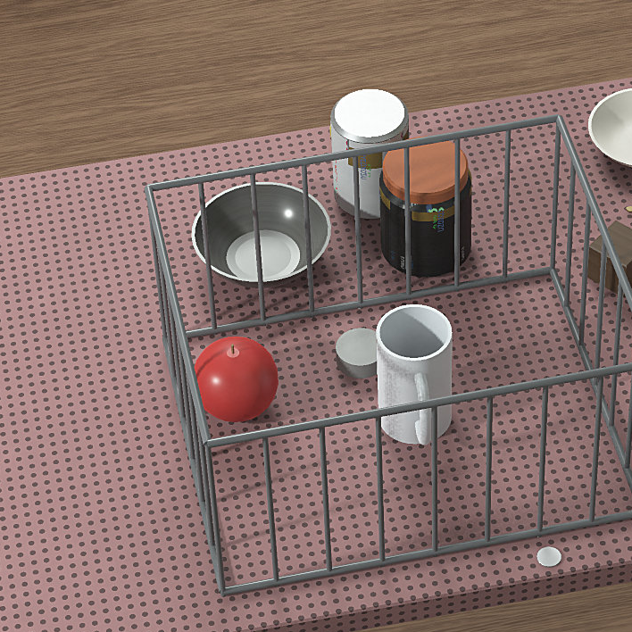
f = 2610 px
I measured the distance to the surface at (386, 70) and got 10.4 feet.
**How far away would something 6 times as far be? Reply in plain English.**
It works out to 62.4 feet.

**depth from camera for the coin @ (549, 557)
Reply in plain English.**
6.2 feet.

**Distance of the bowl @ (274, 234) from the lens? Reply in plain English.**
It's 7 feet away.

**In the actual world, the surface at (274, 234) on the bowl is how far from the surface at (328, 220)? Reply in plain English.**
It comes to 0.2 feet.

